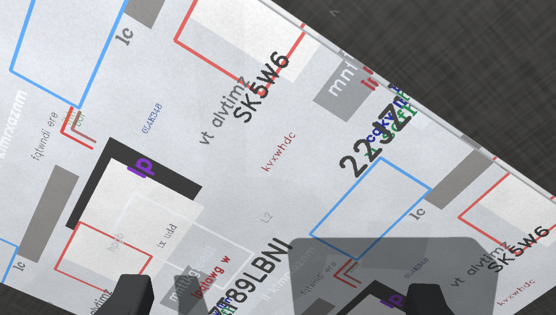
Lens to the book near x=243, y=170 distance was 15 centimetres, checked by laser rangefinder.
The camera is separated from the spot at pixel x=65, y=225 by 16.7 centimetres.
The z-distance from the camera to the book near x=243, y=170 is 15 centimetres.
